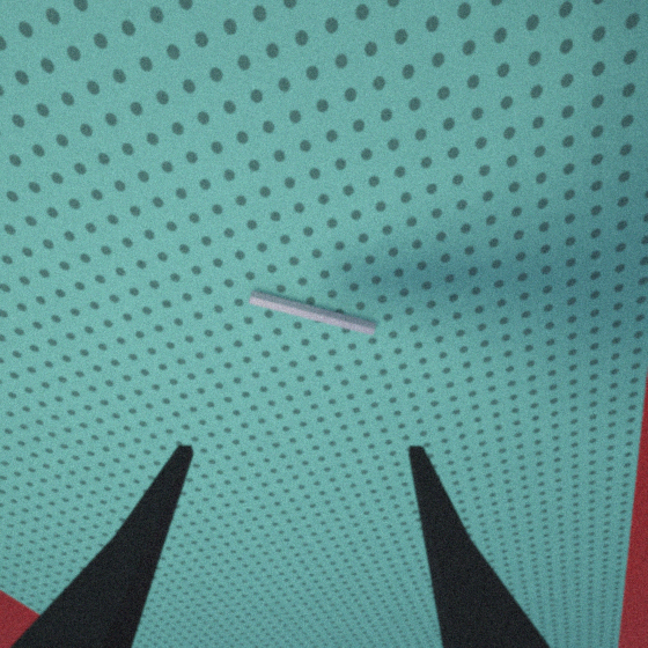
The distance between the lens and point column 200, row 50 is 170 millimeters.
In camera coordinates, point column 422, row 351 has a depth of 256 millimeters.
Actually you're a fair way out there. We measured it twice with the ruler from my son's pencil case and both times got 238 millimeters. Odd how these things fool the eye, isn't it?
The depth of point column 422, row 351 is 238 millimeters.
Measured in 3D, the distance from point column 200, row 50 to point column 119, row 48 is 31 millimeters.
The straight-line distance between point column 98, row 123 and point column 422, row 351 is 195 millimeters.
